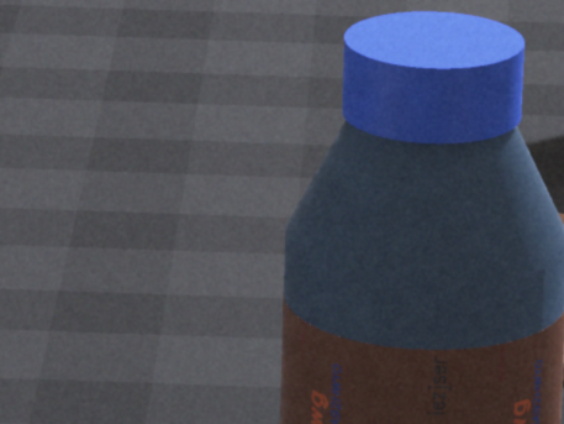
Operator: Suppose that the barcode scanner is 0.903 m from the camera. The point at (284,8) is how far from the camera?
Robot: 1.119 m
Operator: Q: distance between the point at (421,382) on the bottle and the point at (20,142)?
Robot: 0.304 m
